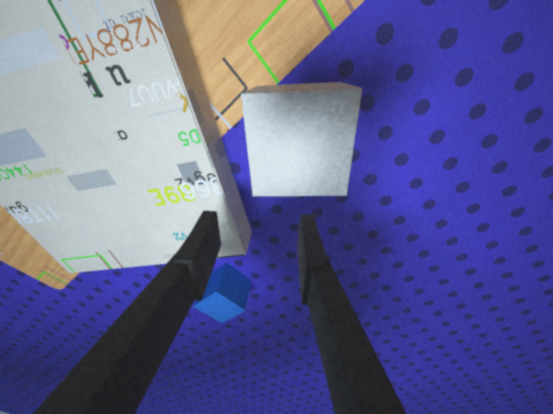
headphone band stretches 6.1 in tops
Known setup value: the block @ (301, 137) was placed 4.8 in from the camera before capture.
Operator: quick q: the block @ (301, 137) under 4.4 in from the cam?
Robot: no
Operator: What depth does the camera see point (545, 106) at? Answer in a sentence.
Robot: The camera is separated from point (545, 106) by 6.3 in.
